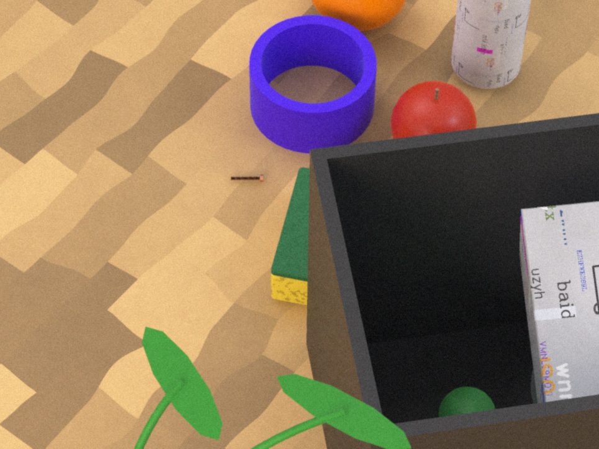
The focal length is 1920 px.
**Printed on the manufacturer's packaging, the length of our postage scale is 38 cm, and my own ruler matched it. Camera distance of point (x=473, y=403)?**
It's roughly 124.9 cm from the lens.

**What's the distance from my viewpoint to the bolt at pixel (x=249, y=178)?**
Estimated at 140 cm.

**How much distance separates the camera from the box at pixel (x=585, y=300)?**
The box at pixel (x=585, y=300) sits about 112.2 cm away.

